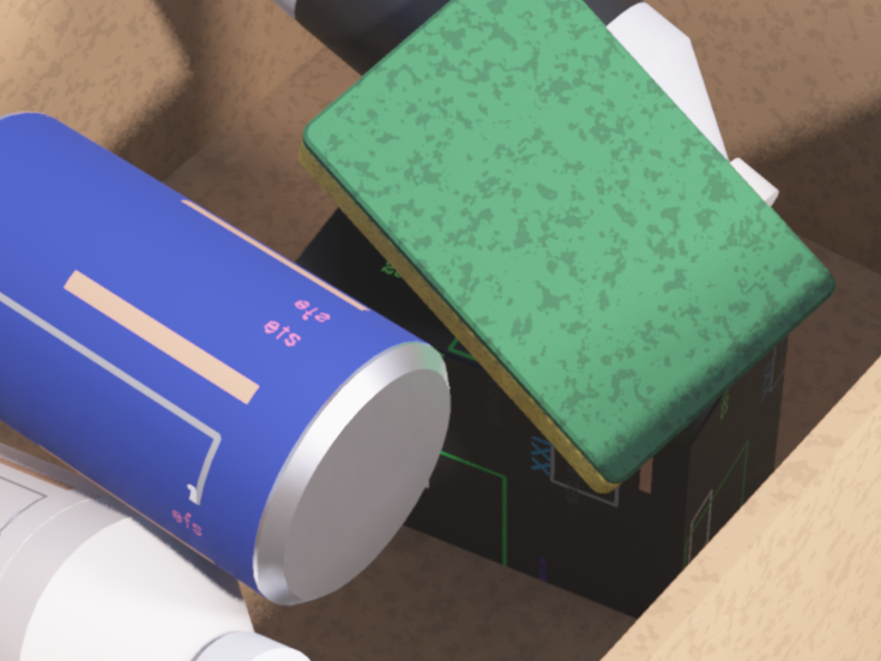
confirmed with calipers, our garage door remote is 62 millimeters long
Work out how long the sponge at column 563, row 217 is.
I'd put the sponge at column 563, row 217 at 112 millimeters.
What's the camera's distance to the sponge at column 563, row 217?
It's 673 millimeters away.
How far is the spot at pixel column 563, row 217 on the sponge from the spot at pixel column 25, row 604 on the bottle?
About 156 millimeters, straight-line.
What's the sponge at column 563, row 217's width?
Looks like 76 millimeters.
